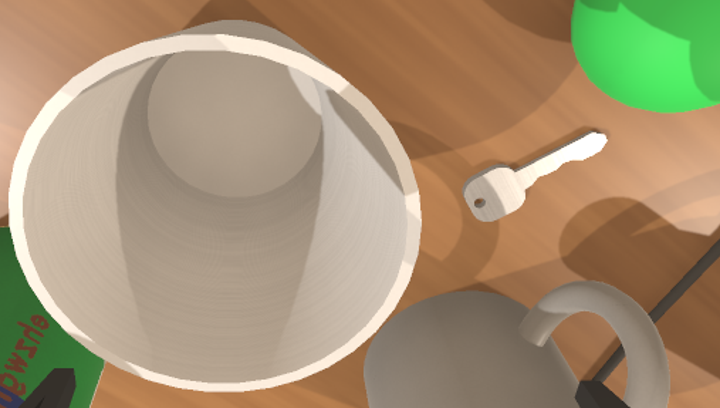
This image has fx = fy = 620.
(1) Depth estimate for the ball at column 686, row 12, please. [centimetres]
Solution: ~15.6 centimeters
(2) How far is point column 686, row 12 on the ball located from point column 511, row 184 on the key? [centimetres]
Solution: ~8.1 centimeters
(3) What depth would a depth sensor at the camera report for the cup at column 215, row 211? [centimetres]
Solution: ~20.4 centimeters
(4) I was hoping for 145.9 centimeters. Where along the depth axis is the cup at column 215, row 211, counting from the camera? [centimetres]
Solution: ~20.4 centimeters
